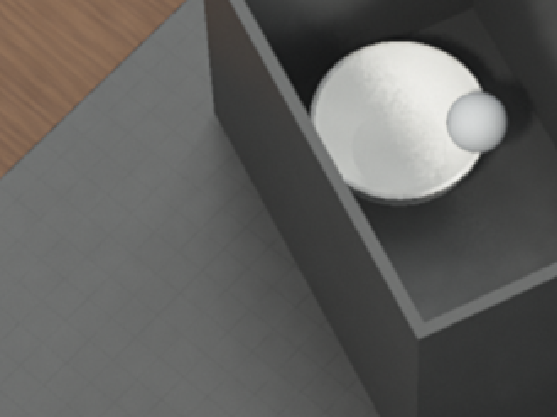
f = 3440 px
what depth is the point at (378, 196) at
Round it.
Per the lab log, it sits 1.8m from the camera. 1.8m
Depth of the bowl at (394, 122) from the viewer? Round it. 1.9m
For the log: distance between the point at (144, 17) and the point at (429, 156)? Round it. 0.8m
